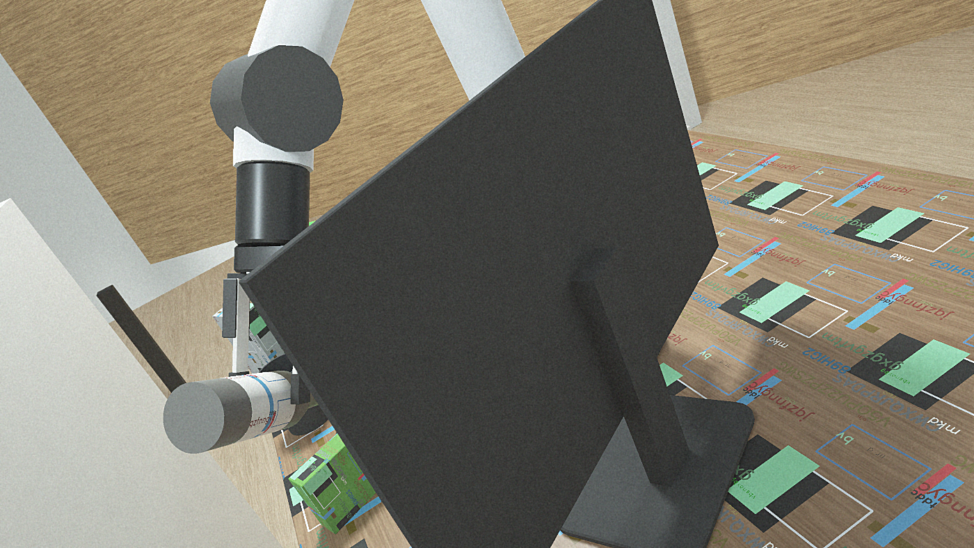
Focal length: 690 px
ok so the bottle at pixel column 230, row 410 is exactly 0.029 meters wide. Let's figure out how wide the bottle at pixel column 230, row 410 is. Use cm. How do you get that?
Actual size = 2.9 cm (as stated)
Answer: 2.9 cm
